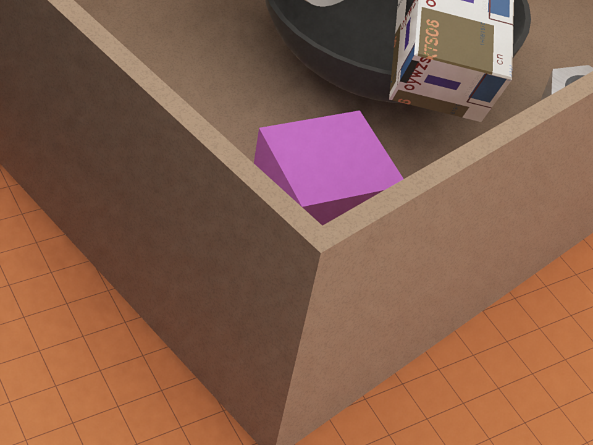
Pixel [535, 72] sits 592 millimeters from the camera.
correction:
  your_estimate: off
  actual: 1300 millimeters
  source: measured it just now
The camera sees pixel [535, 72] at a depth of 1300 millimeters.
